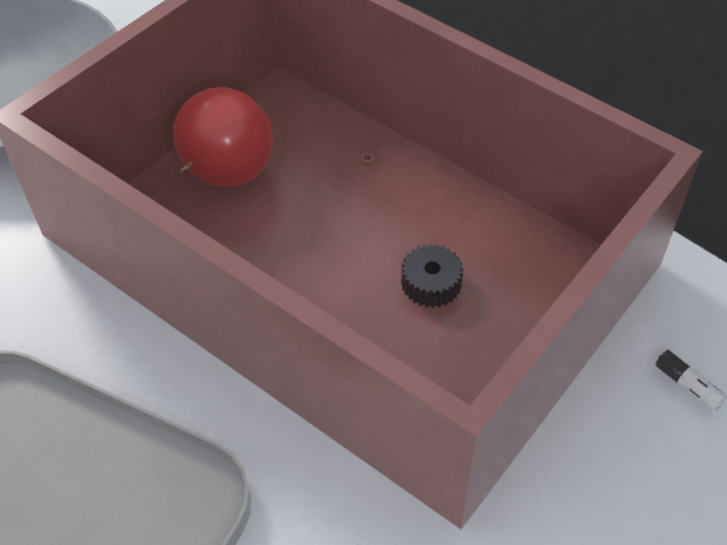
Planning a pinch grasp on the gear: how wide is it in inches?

About 1.7 inches.

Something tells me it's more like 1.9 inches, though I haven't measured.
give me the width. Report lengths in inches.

About 1.7 inches.

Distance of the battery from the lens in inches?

About 25.5 inches.

